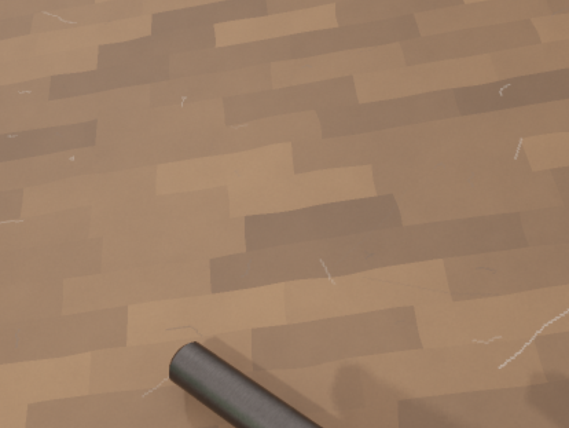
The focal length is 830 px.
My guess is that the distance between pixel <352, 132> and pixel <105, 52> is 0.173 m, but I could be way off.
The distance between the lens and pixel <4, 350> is 0.221 m.
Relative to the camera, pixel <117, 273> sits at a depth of 0.232 m.
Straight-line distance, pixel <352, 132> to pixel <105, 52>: 0.1 m.
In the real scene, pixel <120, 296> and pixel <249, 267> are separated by 0.037 m, point to point.
